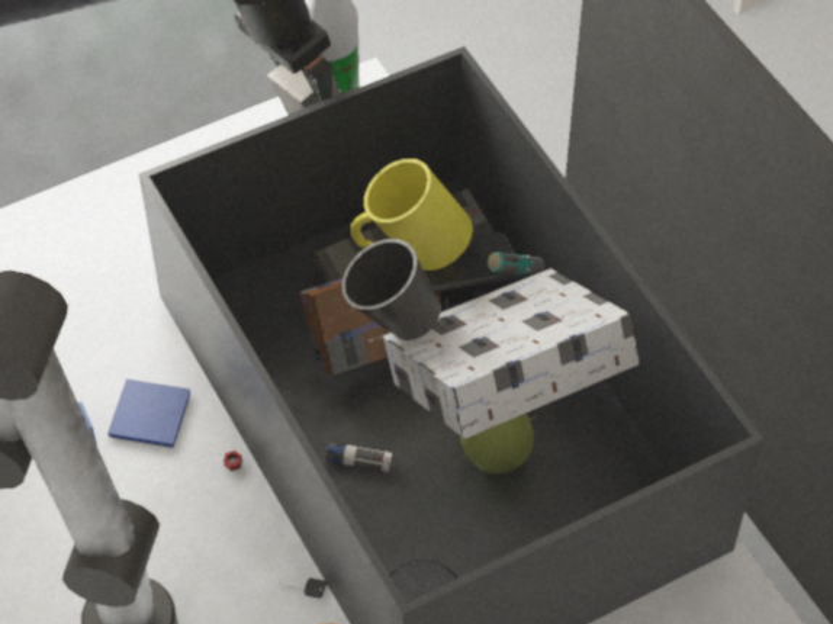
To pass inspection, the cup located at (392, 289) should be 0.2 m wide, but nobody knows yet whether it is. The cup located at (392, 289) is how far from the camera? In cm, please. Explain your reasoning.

Real size ≈ 7.7 cm
Edges: (359, 309), (426, 275)
Apparent size = √((426 - 359)² + (309 - 275)²) = 75 px
Focal length ≈ 1960 px
Depth = focal length · real size / apparent size = 1960 · 7.7 / 75 = 201.2 cm
